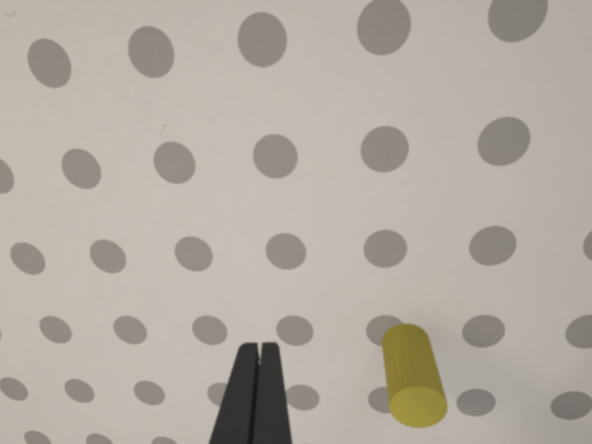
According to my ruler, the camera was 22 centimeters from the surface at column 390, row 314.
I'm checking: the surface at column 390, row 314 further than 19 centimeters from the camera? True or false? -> True.
